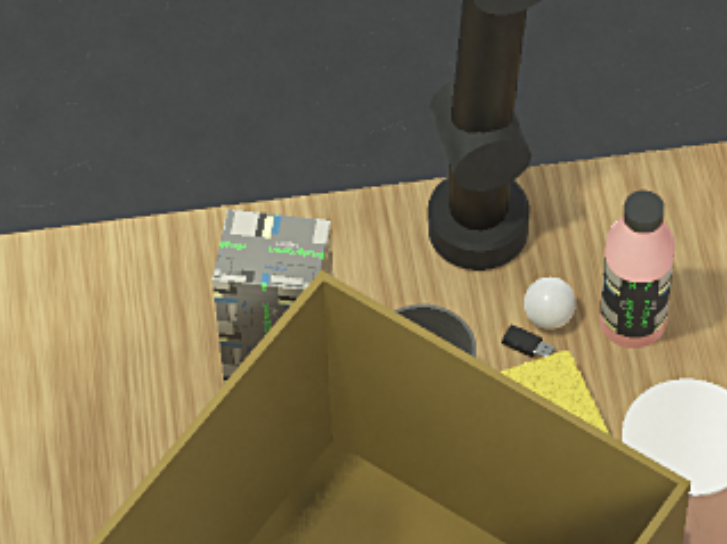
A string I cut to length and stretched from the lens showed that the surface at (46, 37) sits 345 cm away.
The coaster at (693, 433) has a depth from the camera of 220 cm.
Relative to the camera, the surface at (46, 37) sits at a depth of 345 cm.
